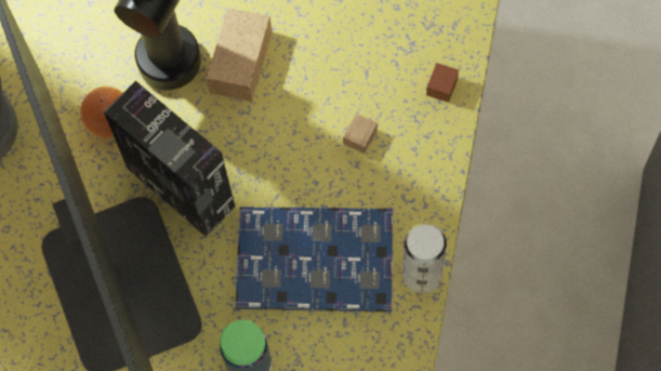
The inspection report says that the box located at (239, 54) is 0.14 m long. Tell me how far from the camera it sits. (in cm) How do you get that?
True size: about 14.0 cm, as given
Edge pixels: (227, 95), (251, 12)
Size in the image = sqrt((251 - 227)^2 + (95 - 12)^2) = 86 px
Focal length: about 1490 px
Distance = focal length * true size / size in the image = 1490 * 14.0 / 86 = 242.6 cm
